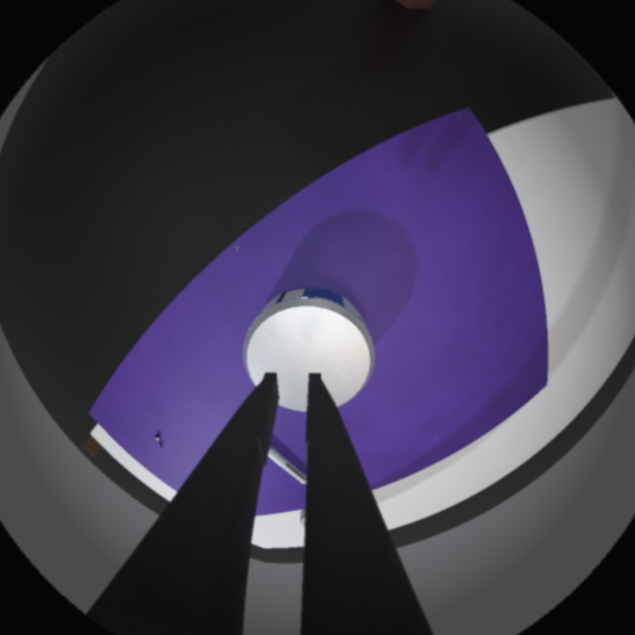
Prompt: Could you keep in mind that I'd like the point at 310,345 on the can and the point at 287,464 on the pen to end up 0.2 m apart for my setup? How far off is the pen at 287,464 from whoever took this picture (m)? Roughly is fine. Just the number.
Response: 0.22

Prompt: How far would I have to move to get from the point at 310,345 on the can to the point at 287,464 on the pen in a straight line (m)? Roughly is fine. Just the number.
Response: 0.17

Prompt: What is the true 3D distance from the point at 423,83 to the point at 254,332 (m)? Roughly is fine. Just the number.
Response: 1.26

